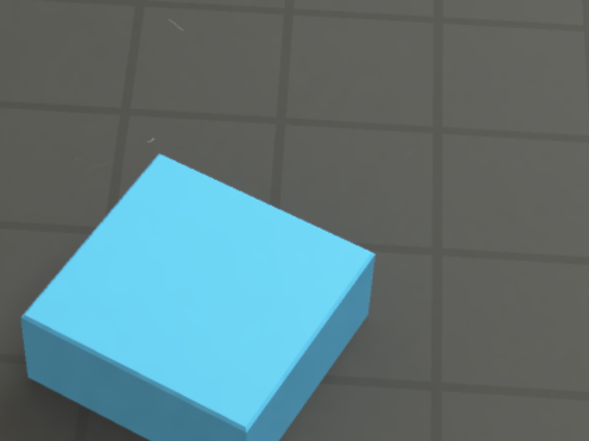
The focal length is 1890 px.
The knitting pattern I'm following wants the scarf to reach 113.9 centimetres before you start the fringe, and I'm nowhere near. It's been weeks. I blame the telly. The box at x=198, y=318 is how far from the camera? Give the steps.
Actual size ≈ 7.0 cm
Opposite edges: (78, 251), (321, 378)
Apparent size = √((321 − 78)² + (378 − 251)²) = 274 px
Distance = focal length × actual size / apparent size = 1890 × 7.0 / 274 = 48.3 cm
